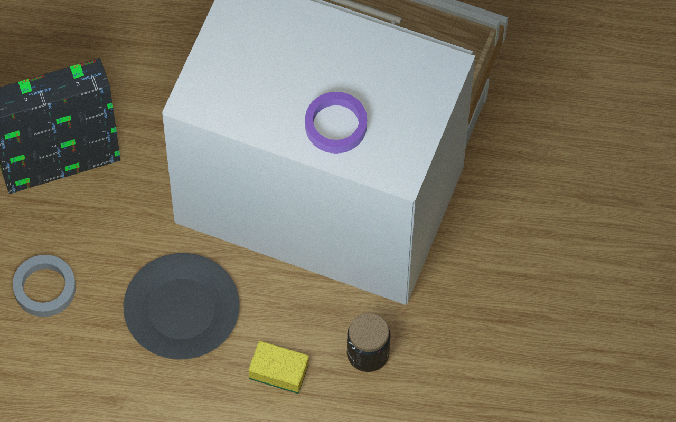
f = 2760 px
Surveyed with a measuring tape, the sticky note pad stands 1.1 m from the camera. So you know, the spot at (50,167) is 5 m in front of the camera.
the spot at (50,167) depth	5 m.
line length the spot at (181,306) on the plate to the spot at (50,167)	0.35 m.
